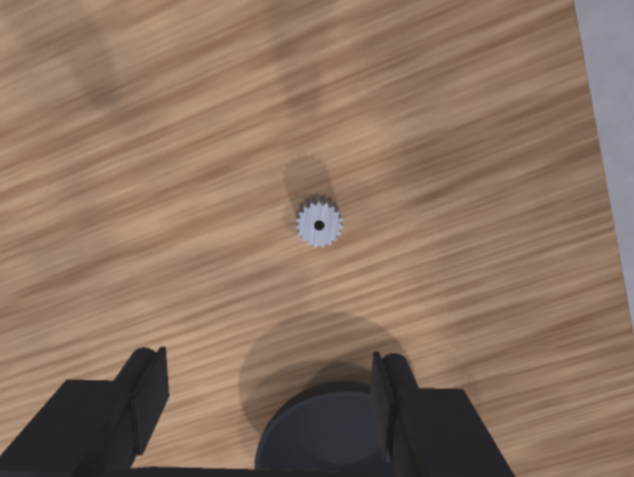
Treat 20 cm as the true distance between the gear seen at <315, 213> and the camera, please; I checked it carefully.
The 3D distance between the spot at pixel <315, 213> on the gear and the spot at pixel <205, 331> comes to 10.3 cm.
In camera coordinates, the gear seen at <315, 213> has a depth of 20 cm.
